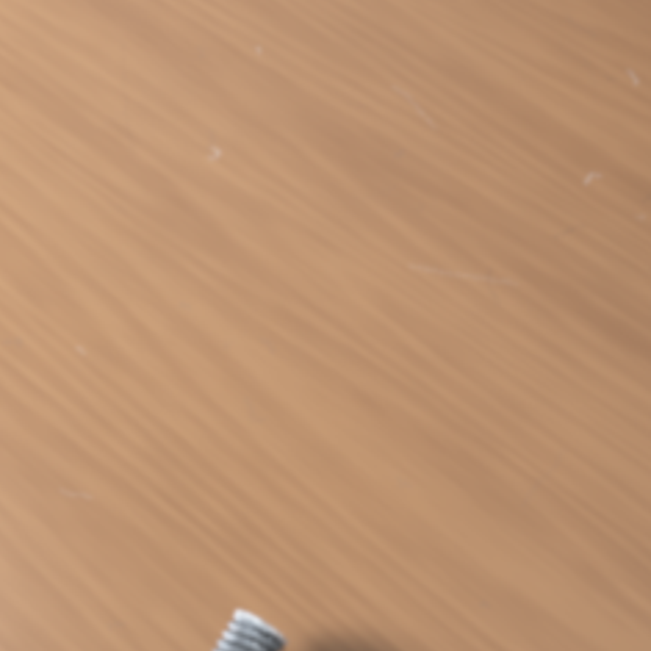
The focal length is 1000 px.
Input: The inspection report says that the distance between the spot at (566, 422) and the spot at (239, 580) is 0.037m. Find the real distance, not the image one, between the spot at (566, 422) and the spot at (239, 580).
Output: 0.037m
